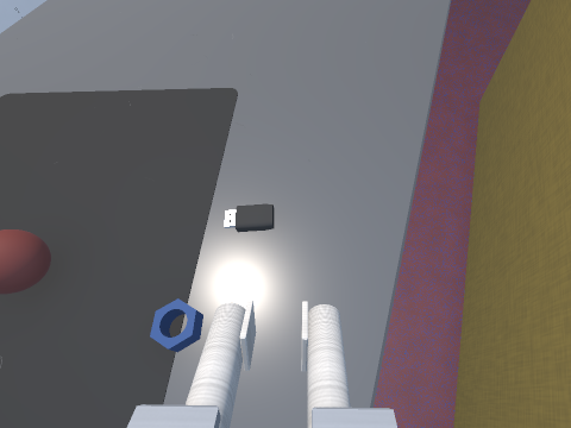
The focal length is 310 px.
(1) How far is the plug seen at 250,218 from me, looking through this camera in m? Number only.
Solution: 0.23
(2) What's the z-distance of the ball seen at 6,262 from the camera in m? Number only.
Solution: 0.204
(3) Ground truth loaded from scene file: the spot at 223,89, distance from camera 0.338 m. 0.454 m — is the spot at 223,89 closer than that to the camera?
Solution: Yep.
